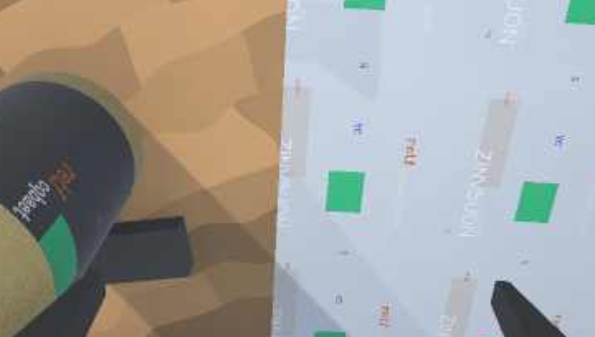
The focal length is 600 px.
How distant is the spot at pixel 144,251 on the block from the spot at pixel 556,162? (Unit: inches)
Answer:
approx. 6.7 inches
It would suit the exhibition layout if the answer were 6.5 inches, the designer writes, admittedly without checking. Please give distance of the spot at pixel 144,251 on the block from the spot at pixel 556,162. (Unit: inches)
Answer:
approx. 6.7 inches
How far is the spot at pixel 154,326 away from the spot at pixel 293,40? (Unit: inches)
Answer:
approx. 5.6 inches
